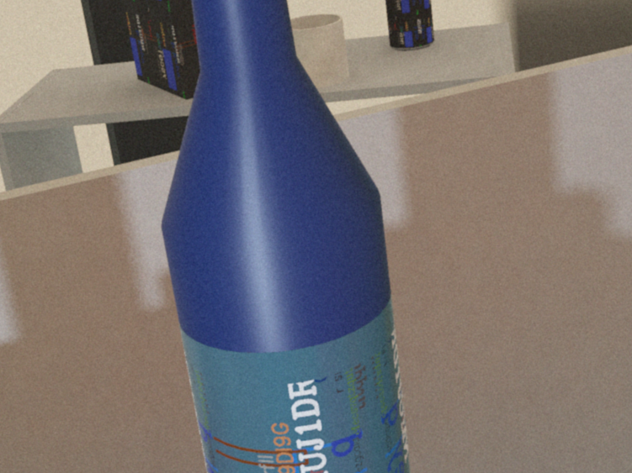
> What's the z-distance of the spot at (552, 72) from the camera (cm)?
102.4 cm.
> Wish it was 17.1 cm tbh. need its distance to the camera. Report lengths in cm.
102.4 cm.
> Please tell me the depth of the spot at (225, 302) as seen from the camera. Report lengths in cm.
38.8 cm.
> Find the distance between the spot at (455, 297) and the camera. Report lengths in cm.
106.5 cm.
